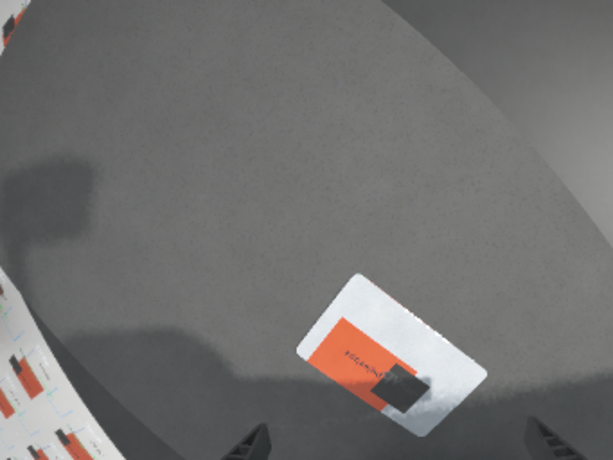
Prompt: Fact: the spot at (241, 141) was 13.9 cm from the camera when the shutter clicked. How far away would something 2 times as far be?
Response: 27.8 cm

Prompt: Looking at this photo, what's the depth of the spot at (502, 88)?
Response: approx. 11.7 cm

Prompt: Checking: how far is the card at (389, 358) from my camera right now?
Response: approx. 13.8 cm

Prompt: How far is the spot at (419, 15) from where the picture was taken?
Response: approx. 12 cm

